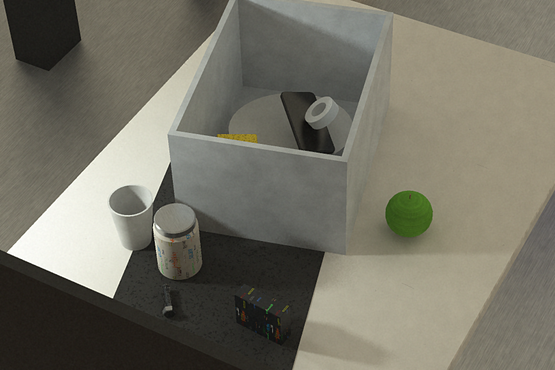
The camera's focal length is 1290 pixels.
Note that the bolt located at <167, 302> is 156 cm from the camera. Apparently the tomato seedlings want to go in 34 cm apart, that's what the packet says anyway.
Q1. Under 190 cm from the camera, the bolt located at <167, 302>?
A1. Yes

